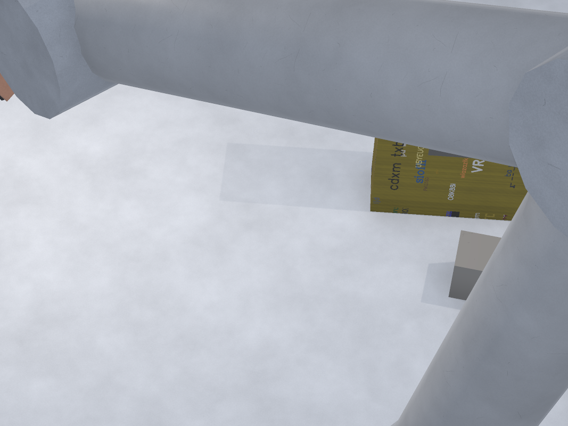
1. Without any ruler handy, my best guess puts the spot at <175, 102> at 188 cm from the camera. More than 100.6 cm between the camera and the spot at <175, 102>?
Yep
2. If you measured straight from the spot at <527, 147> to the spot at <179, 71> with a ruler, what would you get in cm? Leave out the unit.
27.6
